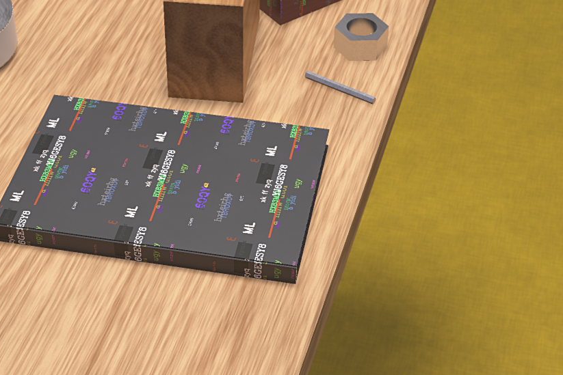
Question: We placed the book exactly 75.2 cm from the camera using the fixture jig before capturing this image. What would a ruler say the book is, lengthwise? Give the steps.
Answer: Distance from the camera ≈ 75.2 cm (your figure)
Edges: (19, 164), (313, 206)
Size in the image = √((313 − 19)² + (206 − 164)²) = 297 px
Focal length ≈ 1270 px
True size = distance from the camera × size in the image / focal length = 75.2 × 297 / 1270 = 17.6 cm
